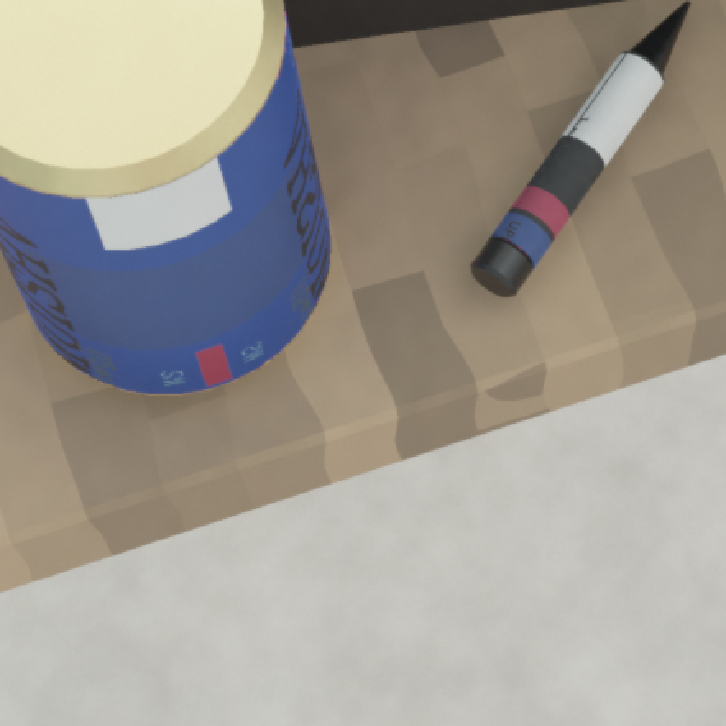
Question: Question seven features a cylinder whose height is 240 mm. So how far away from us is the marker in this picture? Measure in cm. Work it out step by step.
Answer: Real span ≈ 1.3 cm
Edges: (565, 130), (608, 160)
Span in the image = √((608 − 565)² + (160 − 130)²) = 52 px
Focal length ≈ 2680 px
Depth = focal length × real span ÷ span in the image = 2680 × 1.3 ÷ 52 = 67.0 cm
